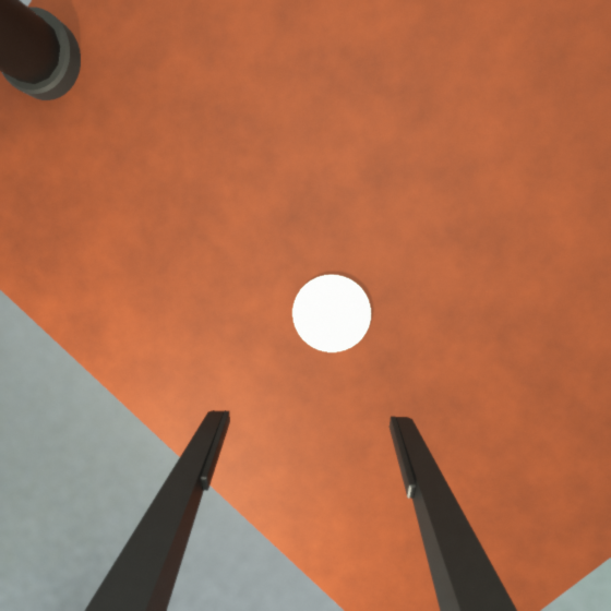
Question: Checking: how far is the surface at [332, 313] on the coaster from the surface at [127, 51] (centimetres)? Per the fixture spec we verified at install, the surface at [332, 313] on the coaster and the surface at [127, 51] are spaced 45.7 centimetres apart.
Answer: 45.7 centimetres

